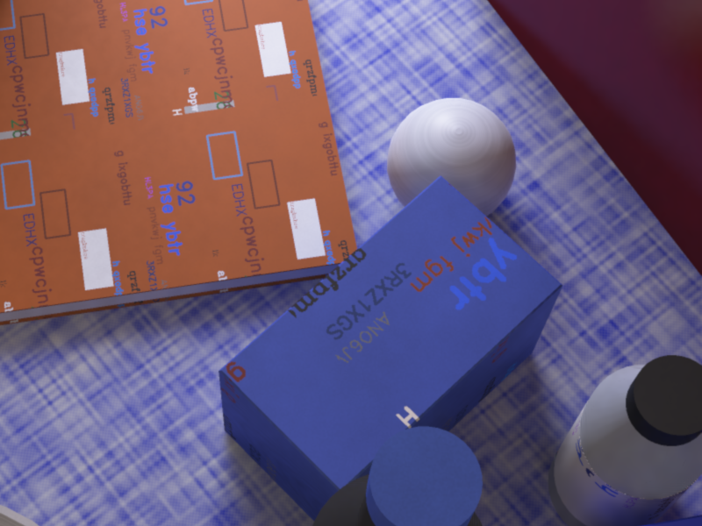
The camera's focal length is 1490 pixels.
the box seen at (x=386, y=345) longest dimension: 14 centimetres.
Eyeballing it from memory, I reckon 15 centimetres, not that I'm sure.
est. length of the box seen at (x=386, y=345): 14 centimetres.
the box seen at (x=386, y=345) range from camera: 58 centimetres.
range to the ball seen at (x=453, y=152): 63 centimetres.
